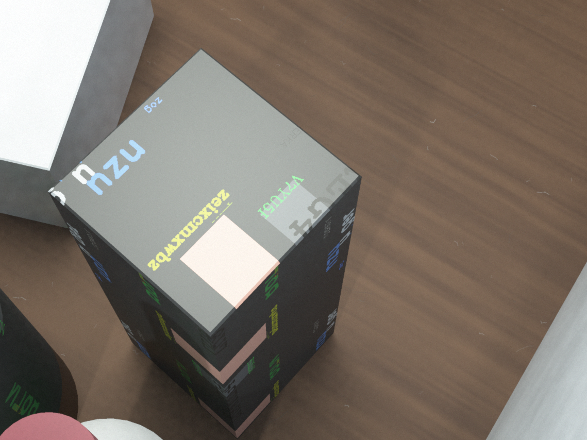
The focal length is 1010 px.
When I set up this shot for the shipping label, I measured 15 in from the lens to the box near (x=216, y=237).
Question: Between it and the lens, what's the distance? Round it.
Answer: 15 in.

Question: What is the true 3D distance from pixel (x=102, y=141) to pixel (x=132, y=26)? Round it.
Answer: 10 in.

